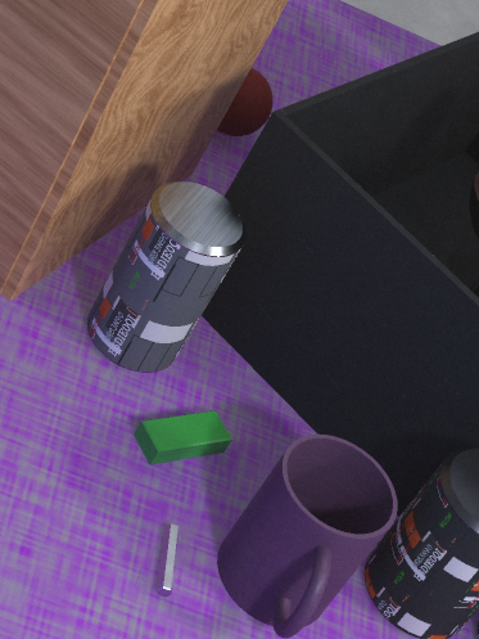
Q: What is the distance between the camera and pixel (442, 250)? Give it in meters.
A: Around 1.397 m.
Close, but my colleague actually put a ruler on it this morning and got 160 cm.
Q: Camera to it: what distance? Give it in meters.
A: It's 1.6 m away.
